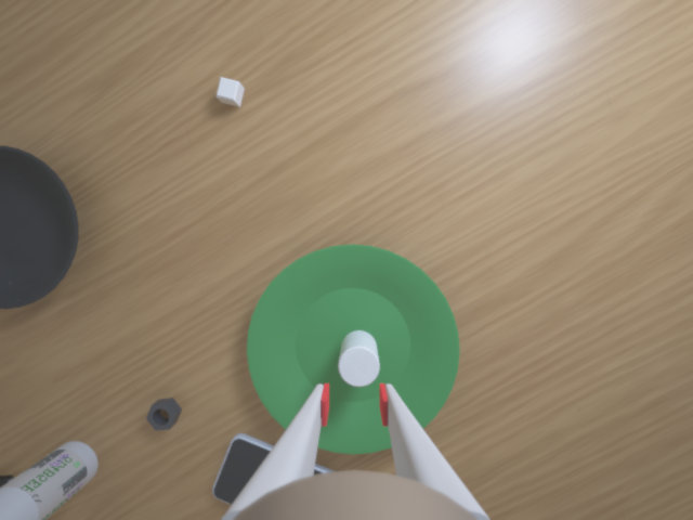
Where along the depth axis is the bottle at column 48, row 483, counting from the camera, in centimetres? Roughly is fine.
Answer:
33
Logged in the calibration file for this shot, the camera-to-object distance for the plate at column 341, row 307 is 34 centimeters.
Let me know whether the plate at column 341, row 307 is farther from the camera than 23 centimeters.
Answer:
yep
